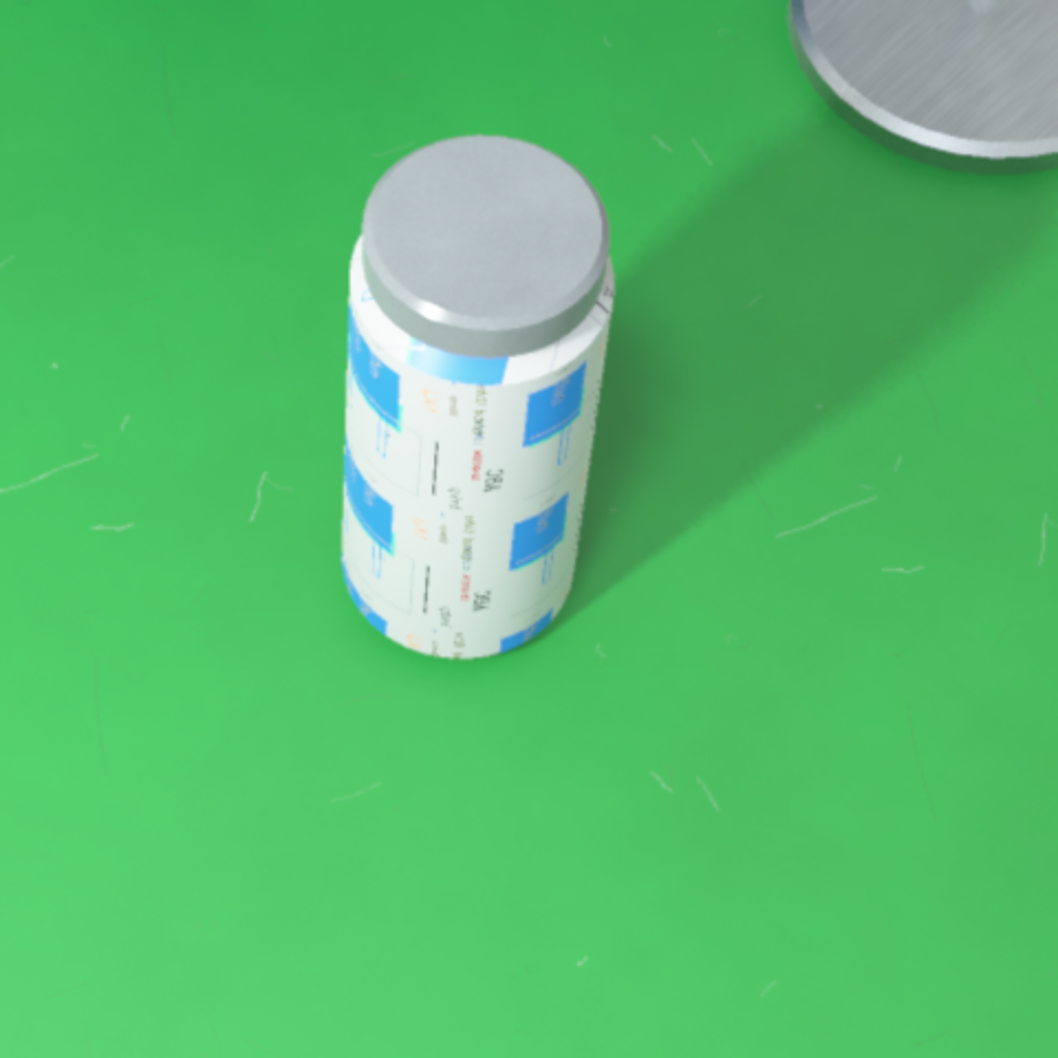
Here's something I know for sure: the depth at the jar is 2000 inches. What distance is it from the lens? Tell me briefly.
2000 inches can't be right. It looks like about 29.2 inches.

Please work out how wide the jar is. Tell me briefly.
About 2.4 inches across.

